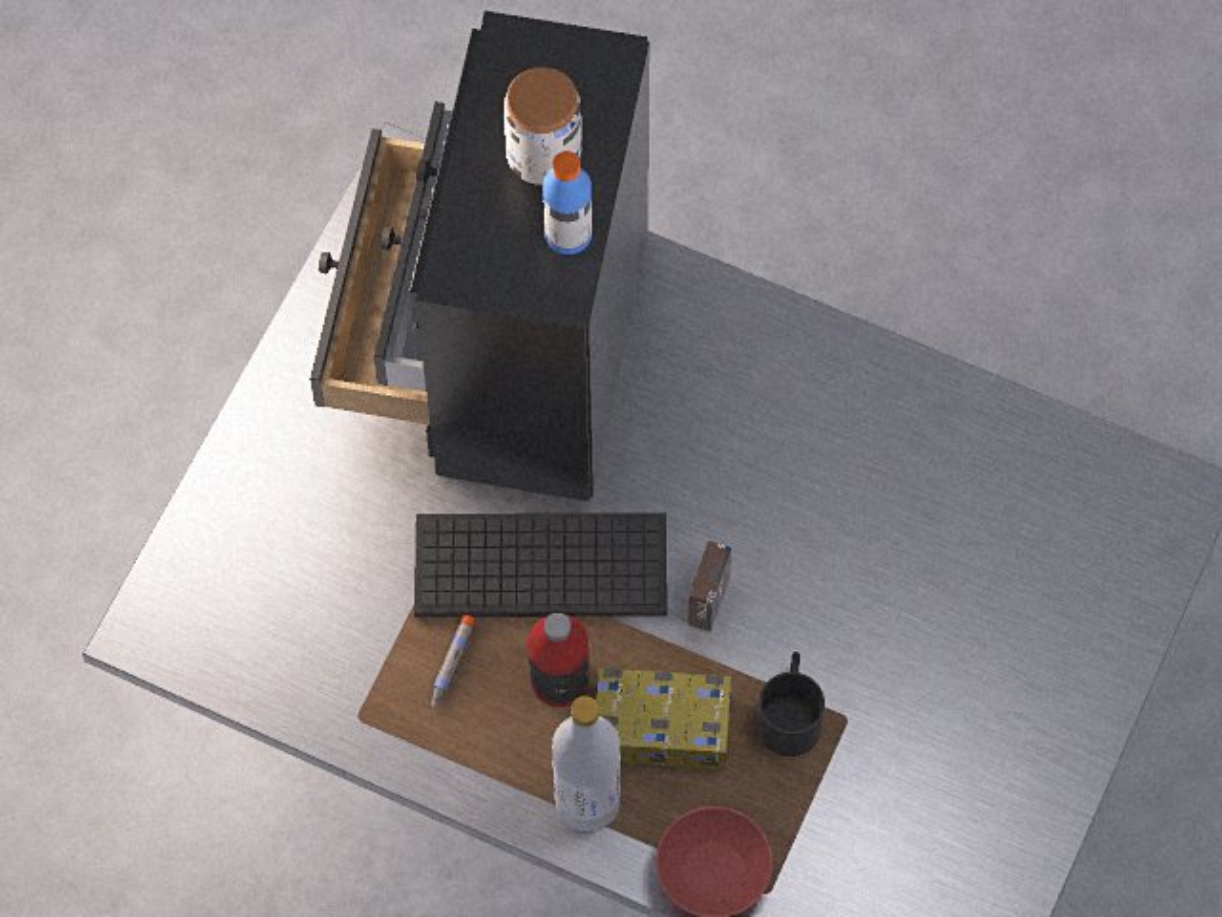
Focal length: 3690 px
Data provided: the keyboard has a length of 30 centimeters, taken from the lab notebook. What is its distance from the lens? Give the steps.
Actual size = 30.0 cm (from the question)
Edges: (415, 564), (665, 564)
Size in pixels = 665 - 415 = 250 px
Distance = focal length · actual size / size in pixels = 3690 · 30.0 / 250 = 442.8 cm
